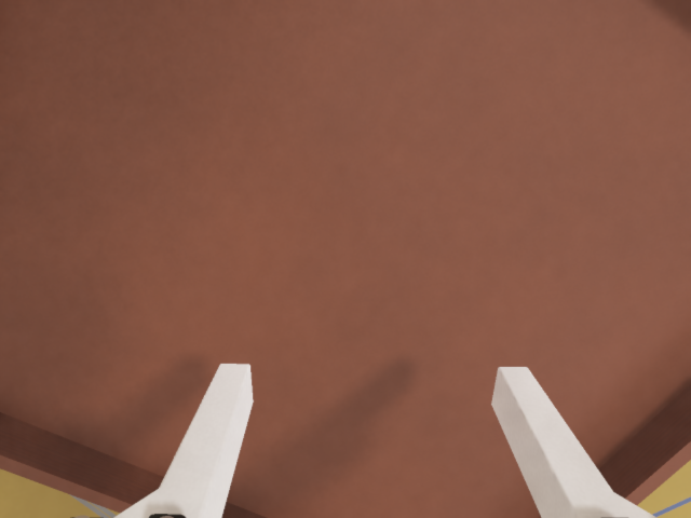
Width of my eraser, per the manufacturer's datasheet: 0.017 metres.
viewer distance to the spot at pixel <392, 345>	0.172 metres
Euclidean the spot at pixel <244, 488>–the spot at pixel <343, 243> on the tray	0.125 metres
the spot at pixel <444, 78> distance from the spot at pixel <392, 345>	0.096 metres
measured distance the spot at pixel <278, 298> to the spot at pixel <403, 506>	0.119 metres
